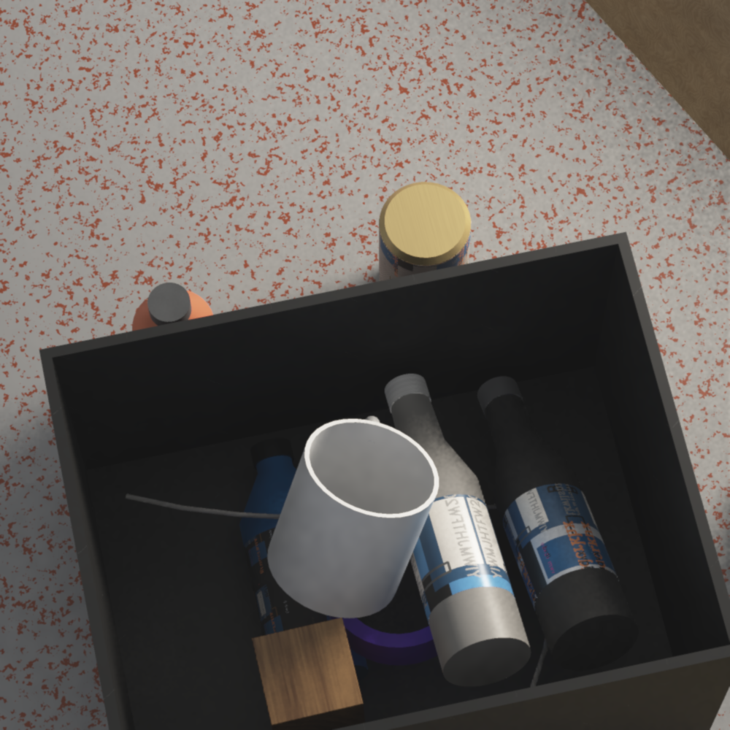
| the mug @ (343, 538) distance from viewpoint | 1.71 metres |
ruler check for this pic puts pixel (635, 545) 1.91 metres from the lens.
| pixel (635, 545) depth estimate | 1.91 metres |
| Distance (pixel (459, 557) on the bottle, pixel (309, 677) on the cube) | 0.13 metres |
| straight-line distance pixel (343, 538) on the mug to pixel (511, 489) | 0.15 metres |
